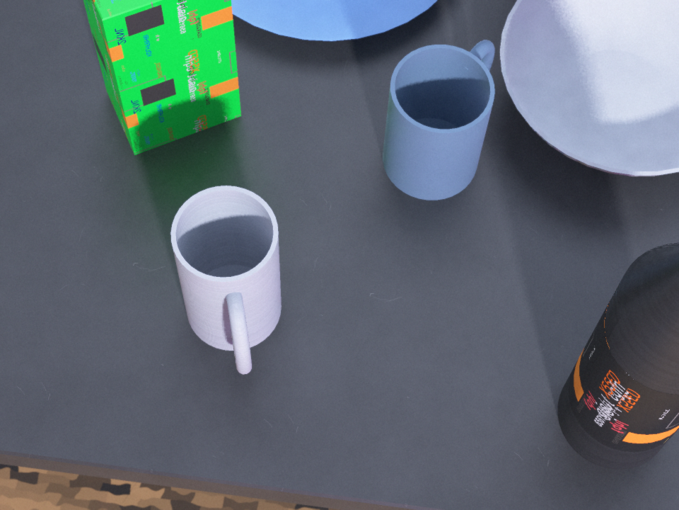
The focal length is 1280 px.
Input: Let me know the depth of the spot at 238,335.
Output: 78.1 centimeters.
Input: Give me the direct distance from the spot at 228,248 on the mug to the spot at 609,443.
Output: 28.3 centimeters.
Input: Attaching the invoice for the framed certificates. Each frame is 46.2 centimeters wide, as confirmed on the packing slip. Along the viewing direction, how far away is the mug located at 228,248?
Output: 87.5 centimeters.
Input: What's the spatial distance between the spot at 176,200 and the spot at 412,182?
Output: 17.1 centimeters.
